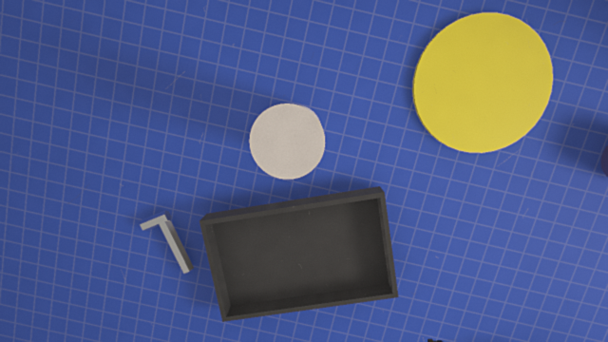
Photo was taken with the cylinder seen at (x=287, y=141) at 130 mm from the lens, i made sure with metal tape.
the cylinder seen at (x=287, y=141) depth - 130 mm
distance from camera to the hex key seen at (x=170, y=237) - 197 mm
